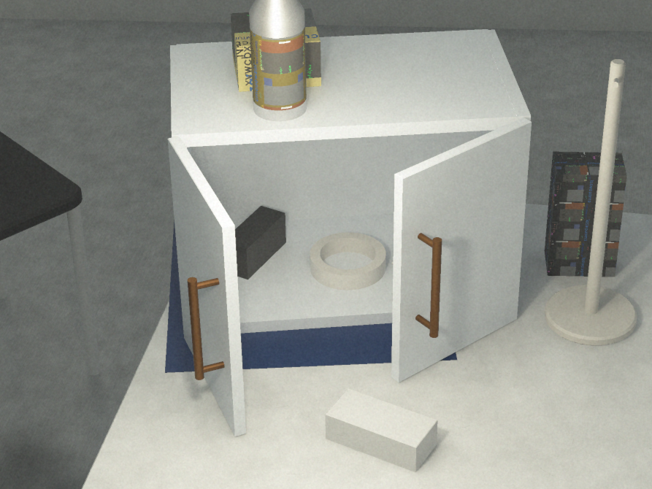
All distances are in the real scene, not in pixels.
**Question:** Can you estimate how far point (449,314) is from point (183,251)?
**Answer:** 1.1 feet

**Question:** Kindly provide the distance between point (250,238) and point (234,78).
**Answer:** 0.8 feet

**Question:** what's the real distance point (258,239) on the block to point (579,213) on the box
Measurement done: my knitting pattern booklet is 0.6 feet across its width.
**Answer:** 1.4 feet

